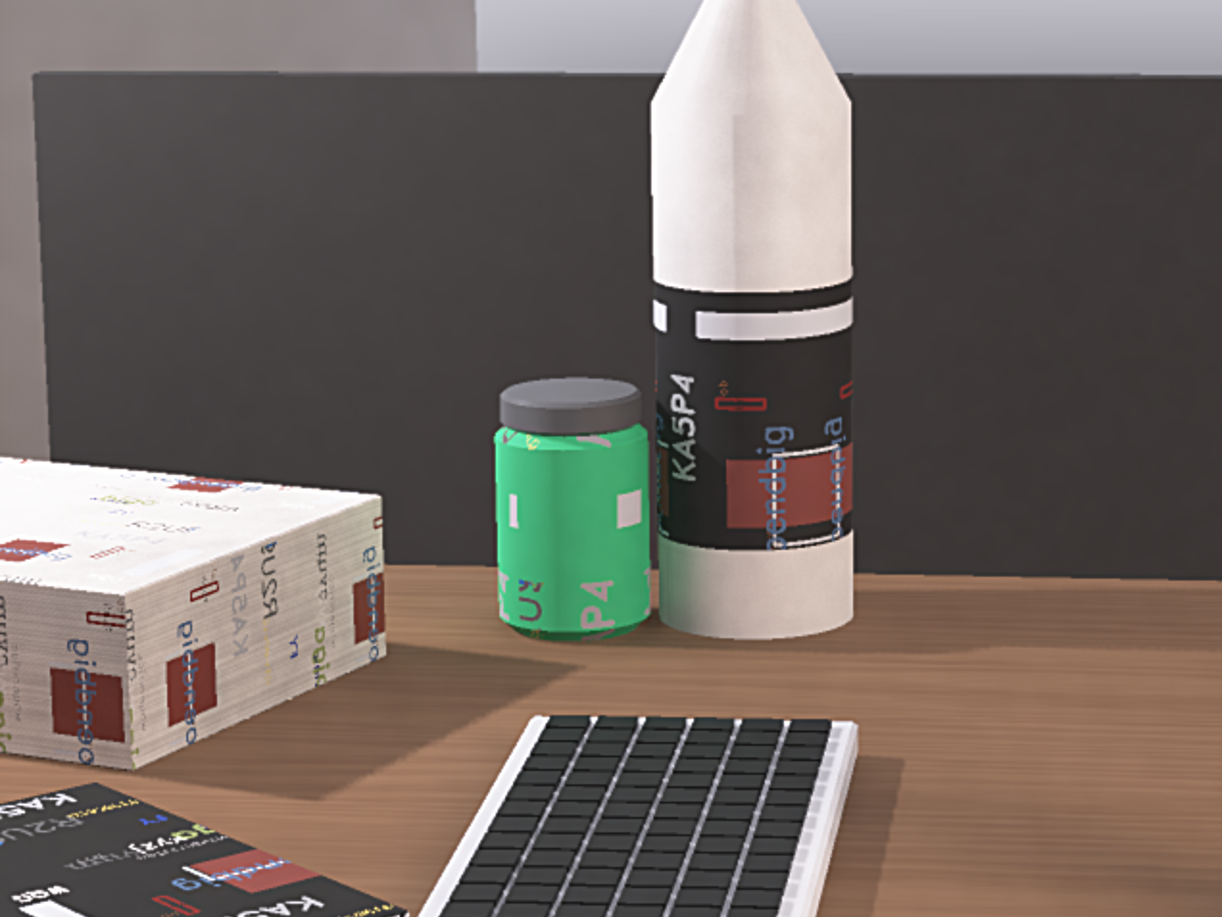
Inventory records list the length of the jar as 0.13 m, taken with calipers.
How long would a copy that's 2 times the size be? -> 0.26 m
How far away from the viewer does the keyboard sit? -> 1.46 m
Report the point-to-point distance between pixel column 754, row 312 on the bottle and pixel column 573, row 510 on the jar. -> 0.13 m
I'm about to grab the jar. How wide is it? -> 0.07 m
